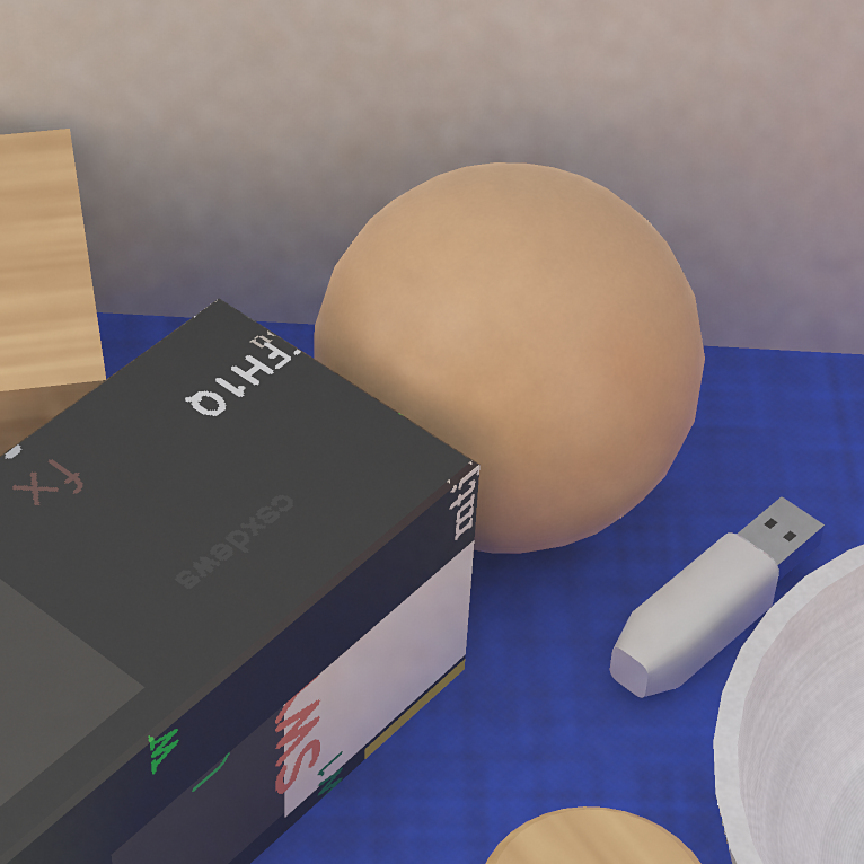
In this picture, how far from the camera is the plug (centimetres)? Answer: 35 cm
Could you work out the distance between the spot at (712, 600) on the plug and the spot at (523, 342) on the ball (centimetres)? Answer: 5 cm
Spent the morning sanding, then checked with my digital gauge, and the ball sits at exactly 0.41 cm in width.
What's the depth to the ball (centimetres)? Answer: 33.1 cm
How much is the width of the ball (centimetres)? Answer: Roughly 5.4 cm. The 0.41 cm figure must have the wrong number or unit.
